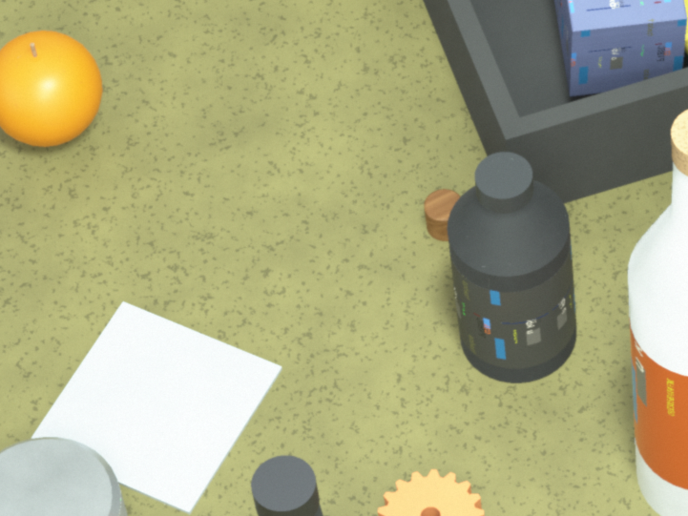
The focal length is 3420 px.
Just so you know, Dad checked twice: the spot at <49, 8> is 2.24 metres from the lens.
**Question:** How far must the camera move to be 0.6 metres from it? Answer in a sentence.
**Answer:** It works out to 1.64 metres.

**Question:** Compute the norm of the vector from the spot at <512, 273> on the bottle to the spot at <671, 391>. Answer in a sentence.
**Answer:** It comes to 0.14 metres.

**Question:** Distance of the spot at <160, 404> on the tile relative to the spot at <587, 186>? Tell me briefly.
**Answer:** 0.3 metres

